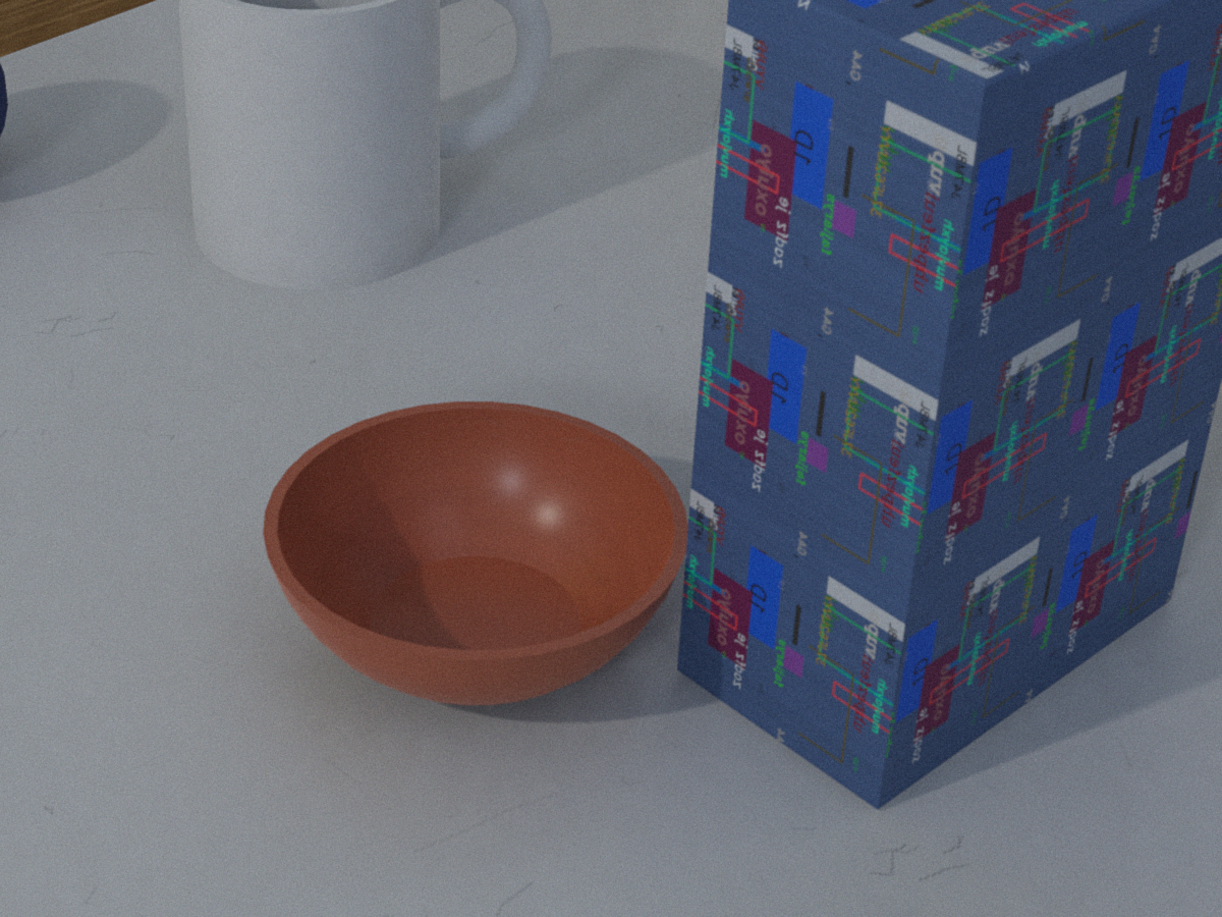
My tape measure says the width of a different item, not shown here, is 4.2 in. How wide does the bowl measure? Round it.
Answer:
I'd estimate 3 in.
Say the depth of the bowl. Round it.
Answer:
It's 22 in away.
